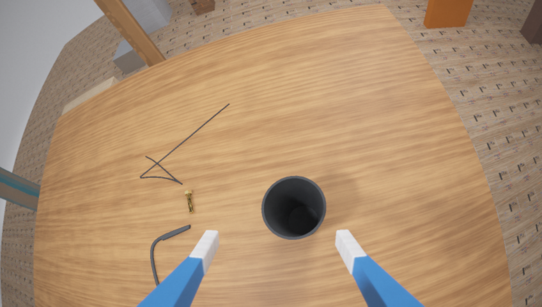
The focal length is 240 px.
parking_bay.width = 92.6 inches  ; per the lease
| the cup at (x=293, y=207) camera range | 14 inches |
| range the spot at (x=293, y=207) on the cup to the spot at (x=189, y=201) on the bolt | 7.2 inches |
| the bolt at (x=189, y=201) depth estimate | 15.9 inches |
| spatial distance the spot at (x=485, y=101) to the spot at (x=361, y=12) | 56.9 inches |
